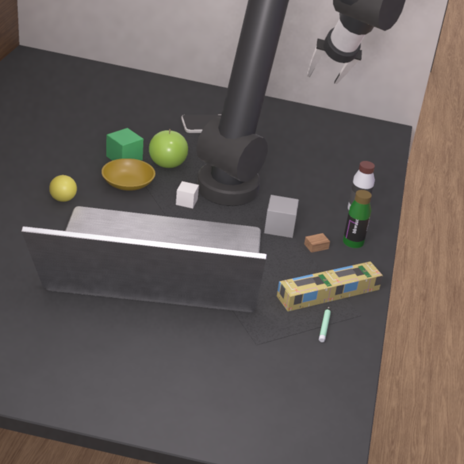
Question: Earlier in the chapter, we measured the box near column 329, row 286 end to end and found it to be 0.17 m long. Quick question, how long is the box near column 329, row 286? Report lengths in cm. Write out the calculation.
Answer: Real span = 17.0 cm (from the question)
There's nothing to calculate: the length is 17.0 cm.
